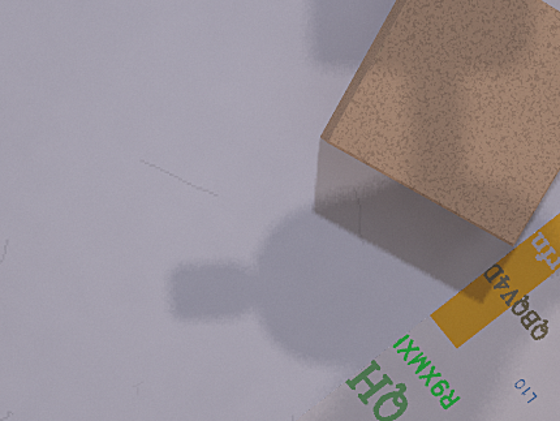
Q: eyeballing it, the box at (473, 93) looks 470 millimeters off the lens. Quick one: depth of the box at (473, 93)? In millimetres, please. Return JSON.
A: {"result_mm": 229}
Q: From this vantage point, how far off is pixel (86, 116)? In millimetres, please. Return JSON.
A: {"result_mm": 254}
